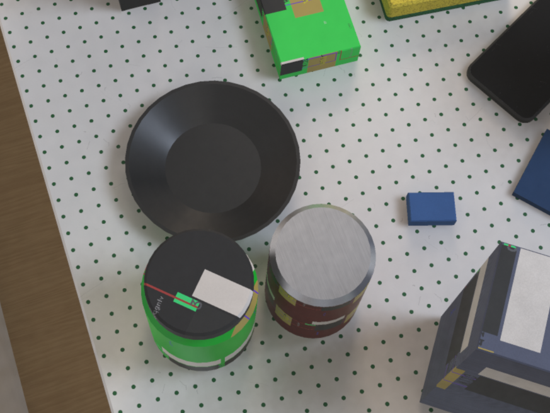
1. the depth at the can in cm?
72.5 centimetres
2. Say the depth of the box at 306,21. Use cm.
89.6 centimetres
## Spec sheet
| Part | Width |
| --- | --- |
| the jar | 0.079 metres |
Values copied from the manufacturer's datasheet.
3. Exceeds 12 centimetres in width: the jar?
Nope
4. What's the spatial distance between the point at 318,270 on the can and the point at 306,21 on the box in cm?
25.2 centimetres
